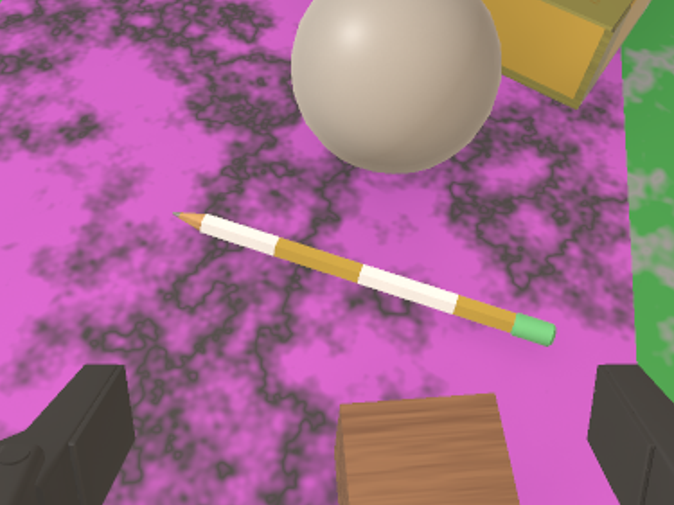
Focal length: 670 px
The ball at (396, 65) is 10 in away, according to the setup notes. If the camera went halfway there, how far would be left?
5 in
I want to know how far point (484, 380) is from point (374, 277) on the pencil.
2.4 in
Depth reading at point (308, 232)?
12 in
